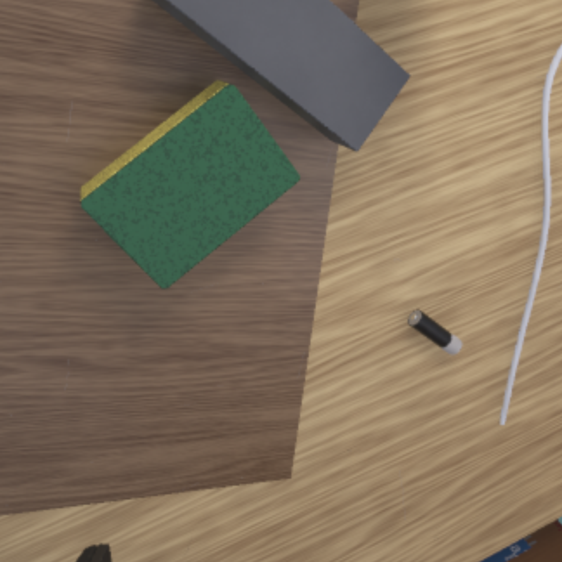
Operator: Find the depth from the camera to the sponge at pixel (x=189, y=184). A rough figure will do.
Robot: roughly 14 in
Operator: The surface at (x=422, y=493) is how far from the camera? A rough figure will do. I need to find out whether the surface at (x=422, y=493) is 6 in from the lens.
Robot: roughly 21 in
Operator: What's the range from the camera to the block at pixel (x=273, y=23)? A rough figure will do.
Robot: roughly 13 in
